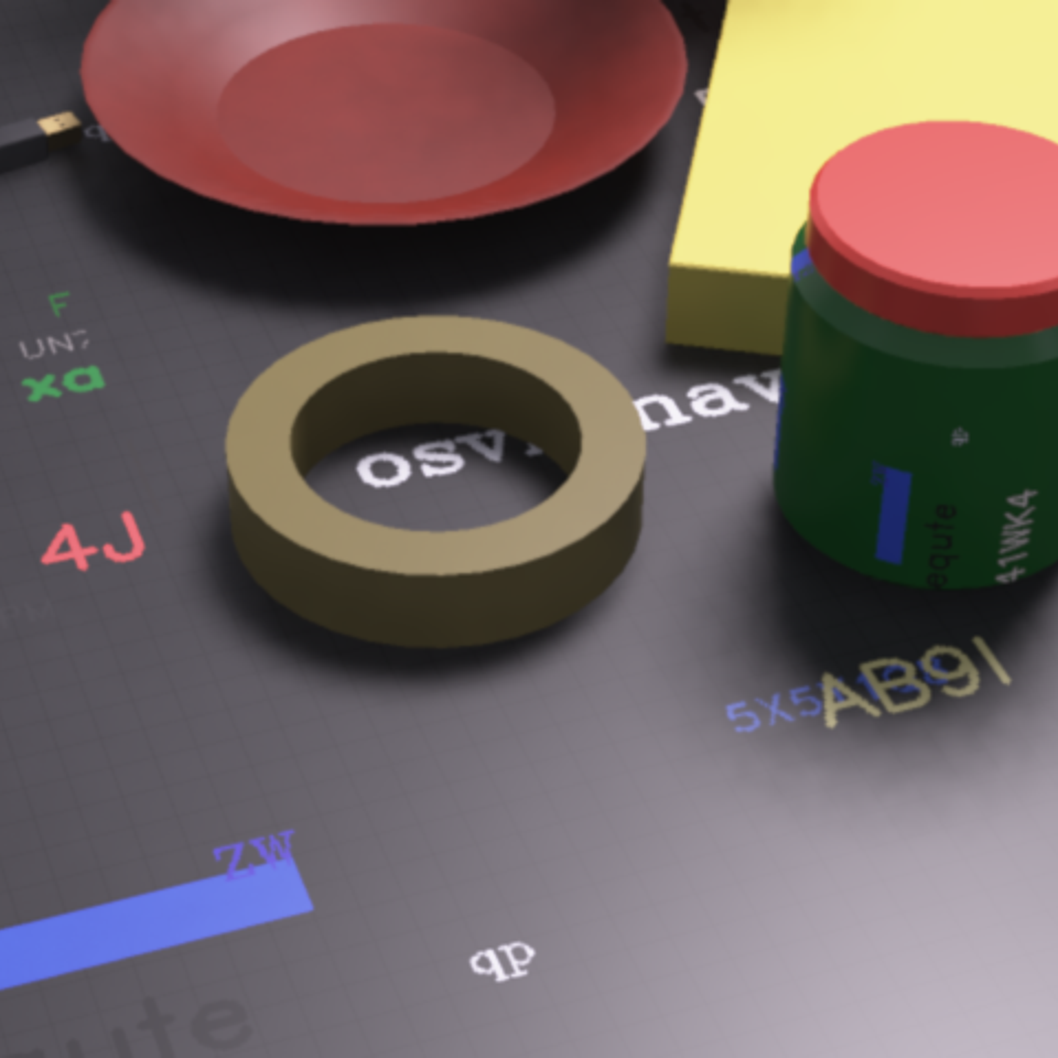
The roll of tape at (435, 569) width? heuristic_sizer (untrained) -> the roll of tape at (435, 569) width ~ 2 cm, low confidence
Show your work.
Distance: about 76.7 cm
Endpoints: (228, 481), (642, 481)
Size in the image = 642 - 228 = 414 px
Focal length: about 3010 px
Actual size = distance * size in the image / focal length = 76.7 * 414 / 3010 = 10.5 cm
